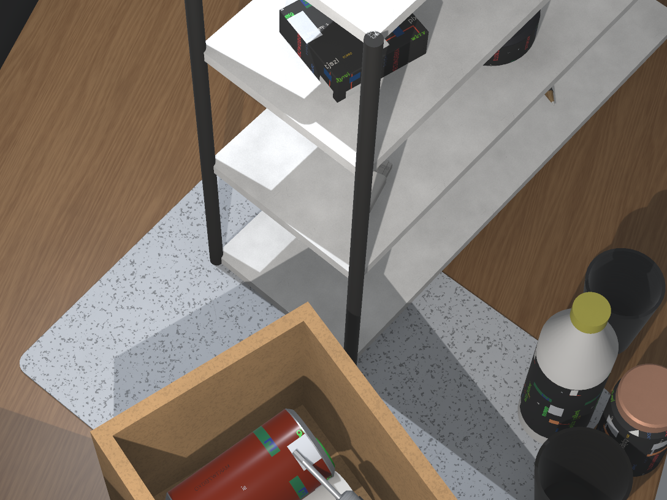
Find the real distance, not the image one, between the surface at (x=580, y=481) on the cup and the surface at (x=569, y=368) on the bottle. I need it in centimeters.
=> My estimate is 15 centimeters.
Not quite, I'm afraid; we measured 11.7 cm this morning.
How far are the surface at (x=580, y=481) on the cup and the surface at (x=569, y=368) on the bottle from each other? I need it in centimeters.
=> Using the given value, 11.7 centimeters.
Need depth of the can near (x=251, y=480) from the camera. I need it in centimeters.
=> 93.7 centimeters from the camera.
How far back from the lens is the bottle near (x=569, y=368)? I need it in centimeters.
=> Depth: 97.5 centimeters.
